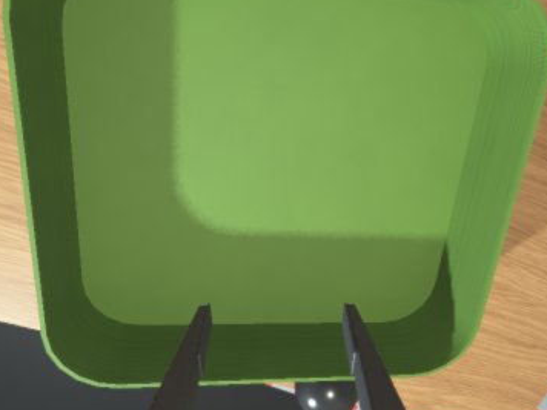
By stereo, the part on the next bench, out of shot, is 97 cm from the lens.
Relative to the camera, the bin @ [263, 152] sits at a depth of 28 cm.
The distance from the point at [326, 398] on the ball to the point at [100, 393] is 131 cm.
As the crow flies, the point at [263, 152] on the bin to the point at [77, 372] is 19 cm.
